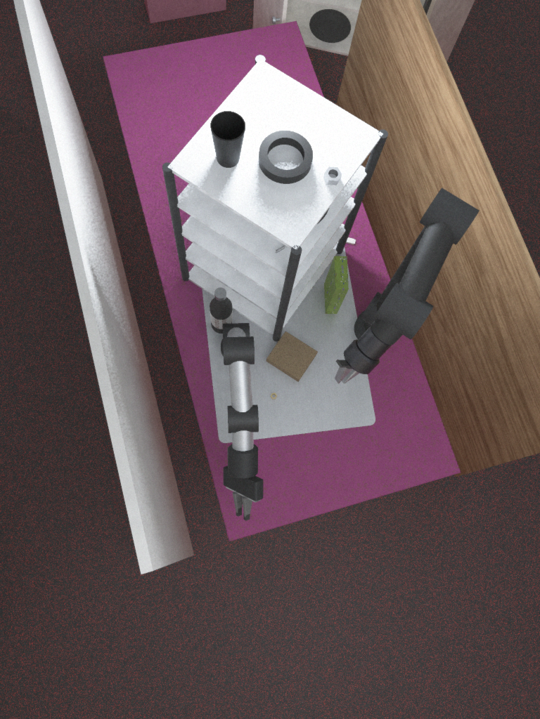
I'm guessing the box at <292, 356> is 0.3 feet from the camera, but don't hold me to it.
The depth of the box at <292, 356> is 5.7 feet.
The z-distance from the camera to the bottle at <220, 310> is 5.3 feet.
